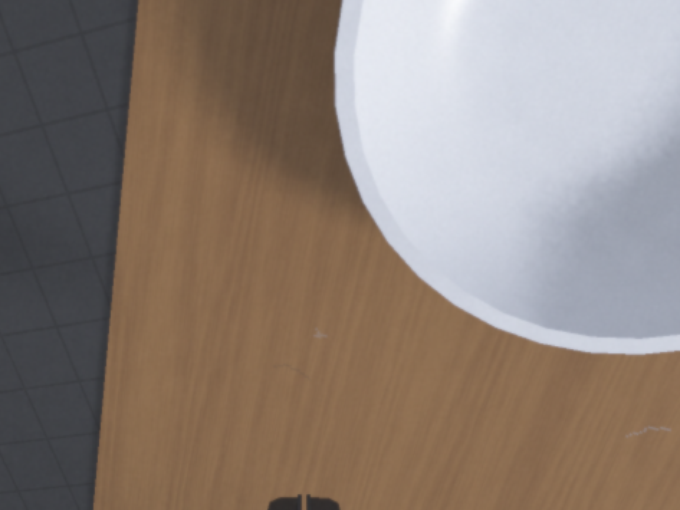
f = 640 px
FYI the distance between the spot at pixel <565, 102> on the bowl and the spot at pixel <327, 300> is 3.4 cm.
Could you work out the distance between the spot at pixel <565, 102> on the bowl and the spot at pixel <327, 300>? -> It's 3.4 cm, as stated.
